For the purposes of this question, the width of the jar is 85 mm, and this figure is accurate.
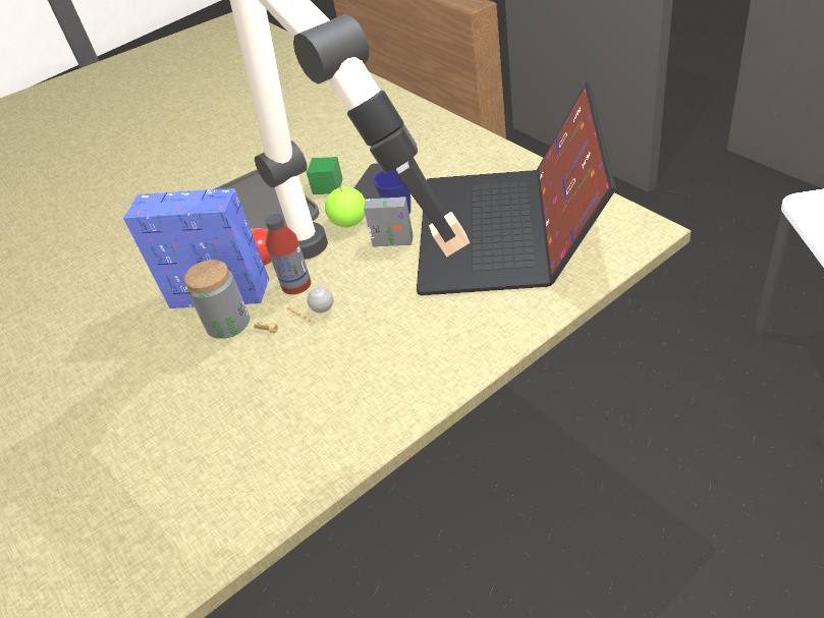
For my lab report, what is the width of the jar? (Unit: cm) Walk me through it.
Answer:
True size = 8.5 cm (your figure)
Answer: 8.5 cm
